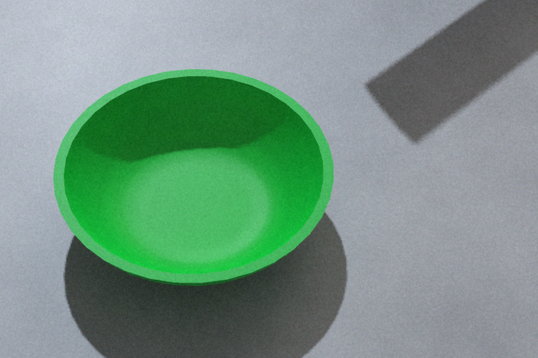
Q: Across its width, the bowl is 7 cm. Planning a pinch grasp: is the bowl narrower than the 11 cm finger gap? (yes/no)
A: yes
